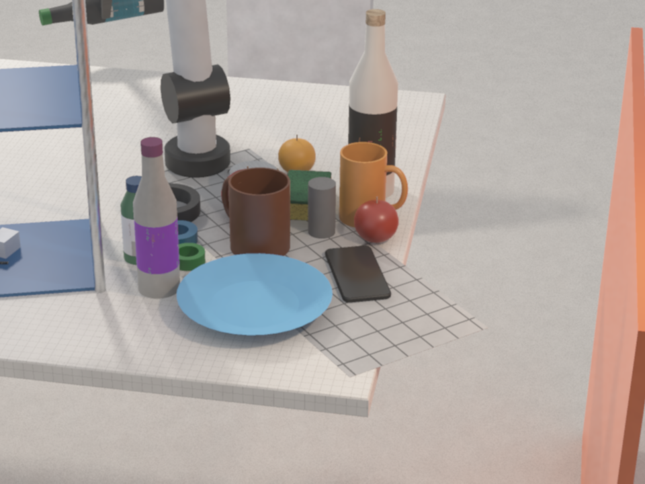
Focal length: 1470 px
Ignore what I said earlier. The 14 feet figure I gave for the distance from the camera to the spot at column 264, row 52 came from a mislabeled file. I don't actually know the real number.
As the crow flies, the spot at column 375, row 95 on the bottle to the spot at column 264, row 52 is 4.4 feet.
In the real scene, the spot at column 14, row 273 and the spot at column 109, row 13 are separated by 2.6 feet, point to point.
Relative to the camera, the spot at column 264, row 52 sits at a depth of 11.6 feet.
